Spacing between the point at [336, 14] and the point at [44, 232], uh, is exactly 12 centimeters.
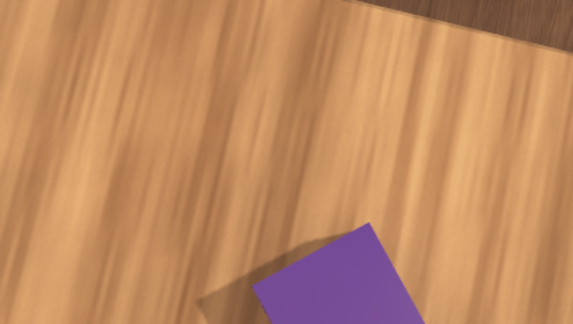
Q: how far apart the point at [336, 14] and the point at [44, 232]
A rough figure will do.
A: 12 centimeters
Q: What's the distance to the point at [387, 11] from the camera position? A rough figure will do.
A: roughly 28 centimeters
